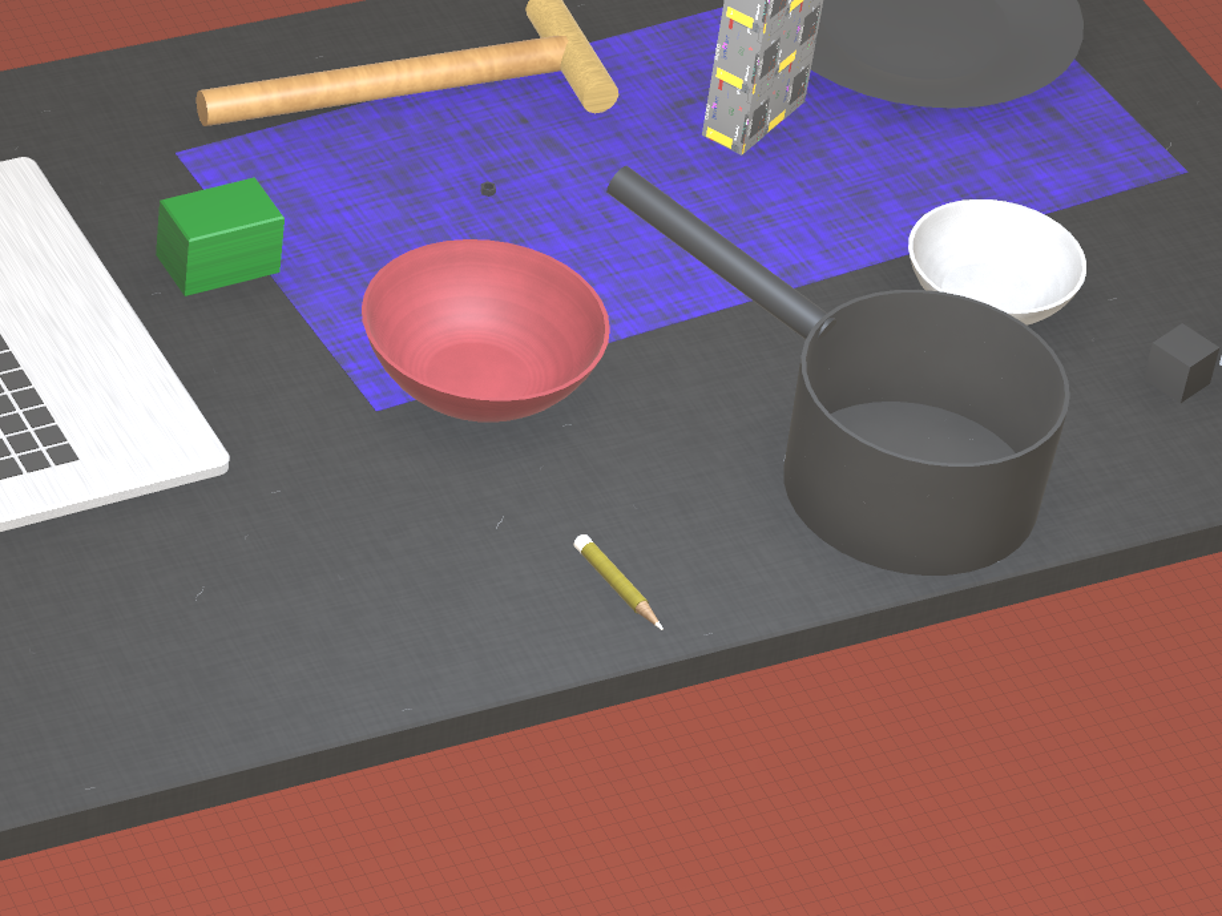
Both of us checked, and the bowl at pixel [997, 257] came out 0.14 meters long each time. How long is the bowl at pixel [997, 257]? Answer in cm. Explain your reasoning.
Physical size = 14.0 cm (your figure)
There's nothing to calculate: the length is 14.0 cm.
